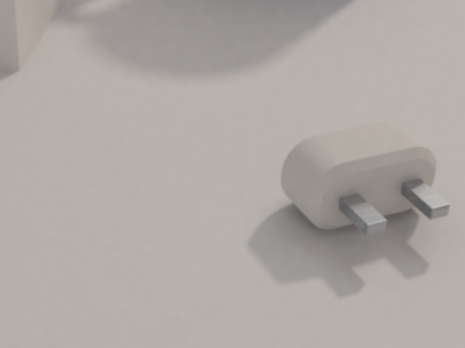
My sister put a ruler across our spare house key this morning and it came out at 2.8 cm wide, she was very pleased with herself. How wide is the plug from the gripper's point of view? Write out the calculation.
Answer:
Depth ≈ 31.2 cm
Edge pixels: (290, 199), (435, 161)
Apparent size = √((435 - 290)² + (199 - 161)²) = 150 px
Focal length ≈ 1040 px
Physical size = depth × apparent size / focal length = 31.2 × 150 / 1040 = 4.5 cm
